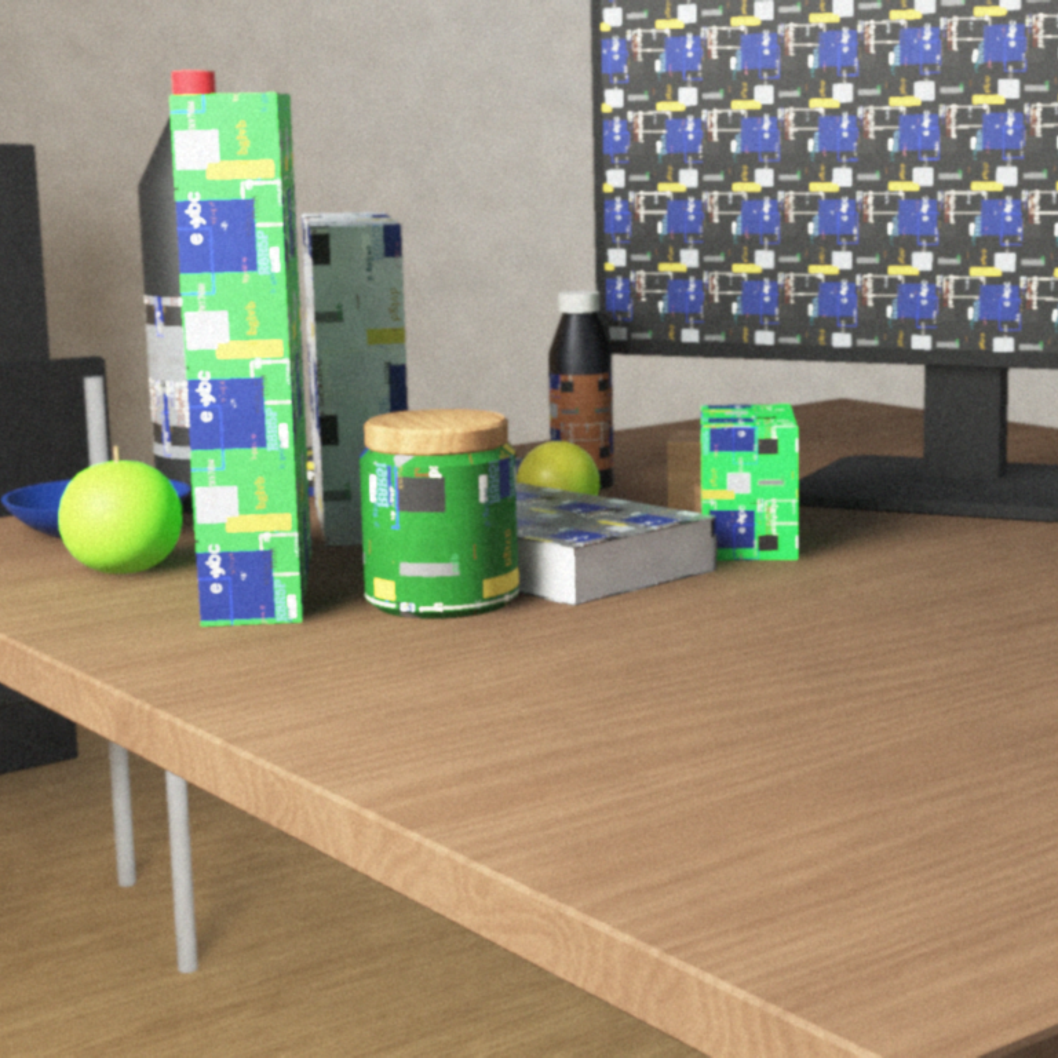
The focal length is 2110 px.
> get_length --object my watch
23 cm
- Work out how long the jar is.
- 12.2 cm.
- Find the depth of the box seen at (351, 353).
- 137.2 cm.
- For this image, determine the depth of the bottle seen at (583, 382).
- 155.2 cm.
